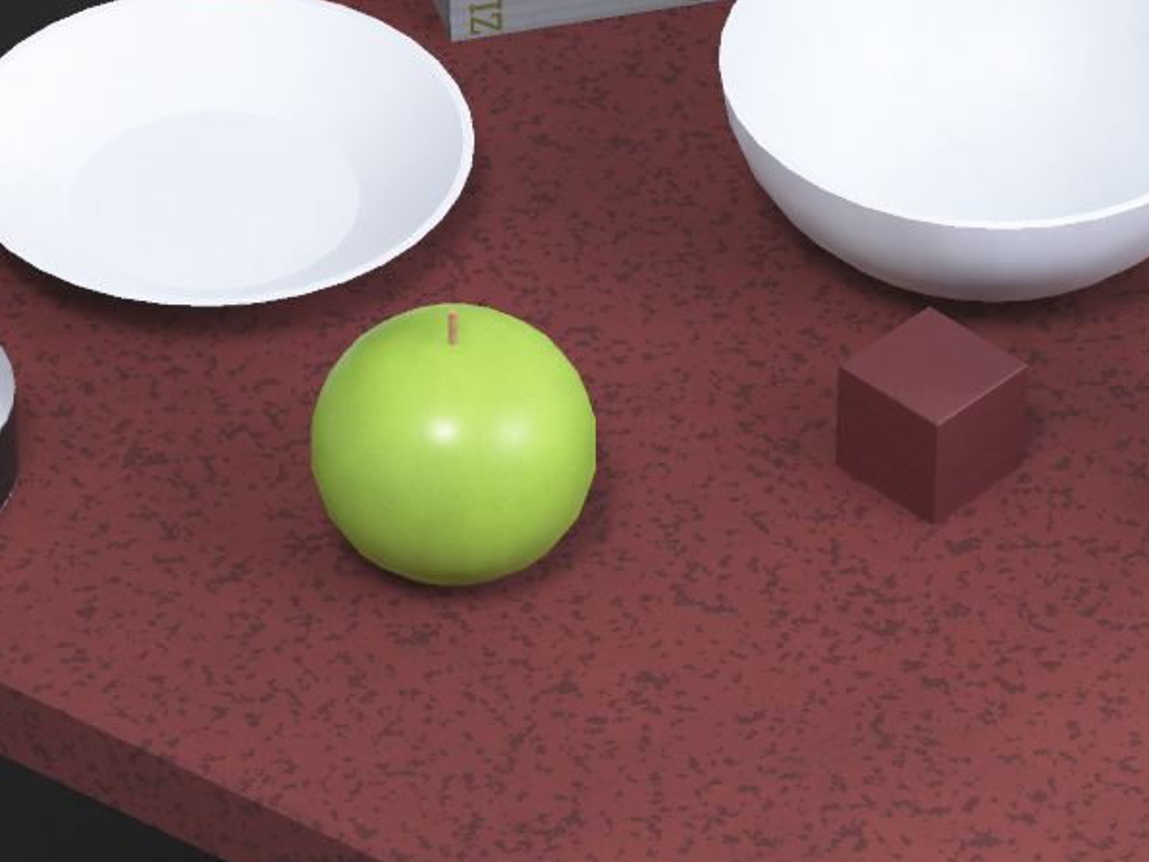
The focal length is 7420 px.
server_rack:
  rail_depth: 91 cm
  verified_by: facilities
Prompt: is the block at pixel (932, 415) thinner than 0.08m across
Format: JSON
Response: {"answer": true}

